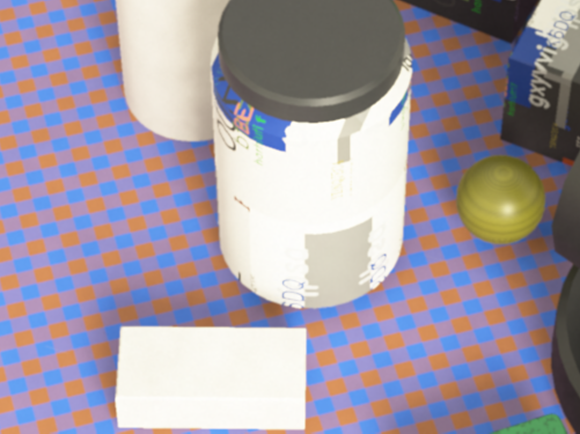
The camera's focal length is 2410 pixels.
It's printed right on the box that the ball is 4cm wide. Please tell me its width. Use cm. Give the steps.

Physical size = 4.0 cm (as stated)
So the width is 4.0 cm.
